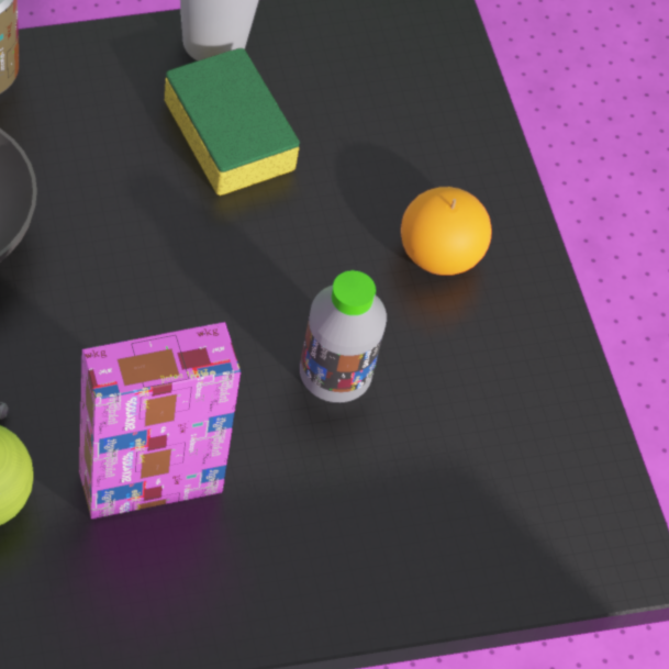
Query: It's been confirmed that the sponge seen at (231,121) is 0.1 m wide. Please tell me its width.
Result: 0.1 m
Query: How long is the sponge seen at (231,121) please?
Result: ~0.15 m
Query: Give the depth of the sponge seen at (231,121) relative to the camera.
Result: ~2.14 m
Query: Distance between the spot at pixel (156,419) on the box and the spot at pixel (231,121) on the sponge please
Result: ~0.45 m
